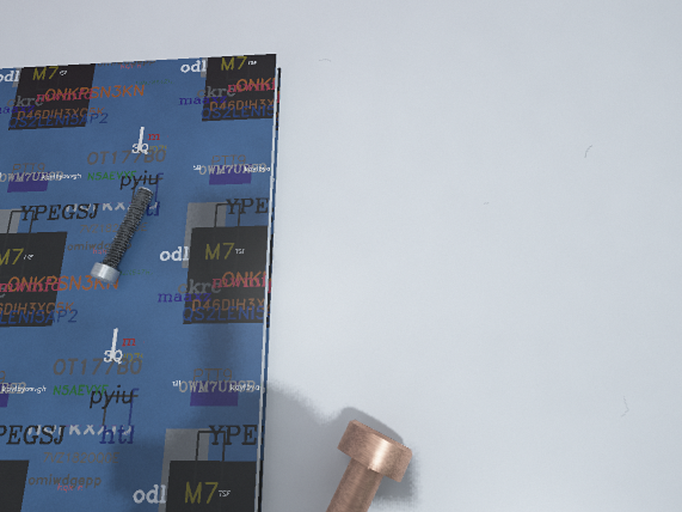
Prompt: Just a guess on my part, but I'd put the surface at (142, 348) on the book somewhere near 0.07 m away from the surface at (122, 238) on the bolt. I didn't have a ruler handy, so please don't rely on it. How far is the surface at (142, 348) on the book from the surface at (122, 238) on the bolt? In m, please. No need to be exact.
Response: 0.05 m

